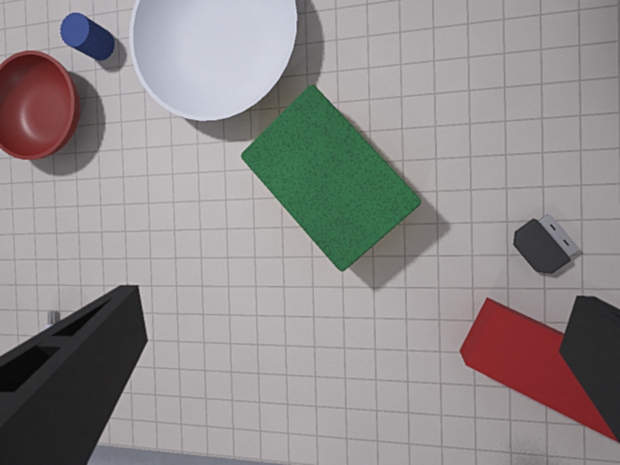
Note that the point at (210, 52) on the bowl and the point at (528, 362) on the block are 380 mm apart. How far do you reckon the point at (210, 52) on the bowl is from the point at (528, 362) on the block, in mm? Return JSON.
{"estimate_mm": 380}
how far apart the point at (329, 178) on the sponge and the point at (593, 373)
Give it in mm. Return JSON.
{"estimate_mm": 243}
